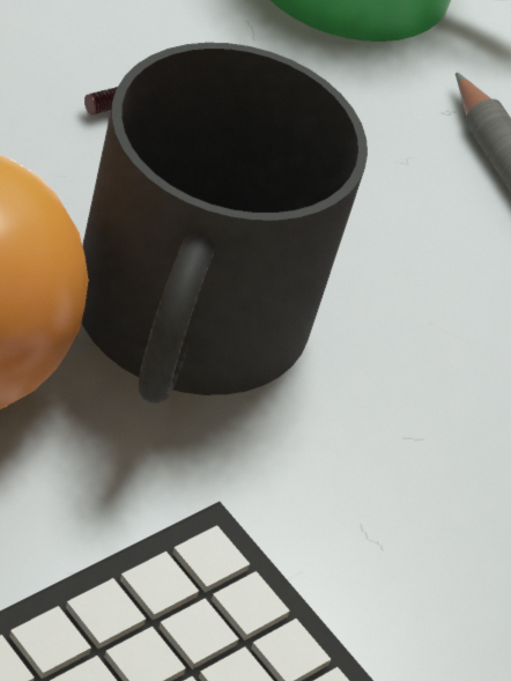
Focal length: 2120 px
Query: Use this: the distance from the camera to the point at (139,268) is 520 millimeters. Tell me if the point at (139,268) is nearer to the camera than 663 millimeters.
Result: yes
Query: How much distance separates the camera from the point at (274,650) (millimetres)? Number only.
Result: 479
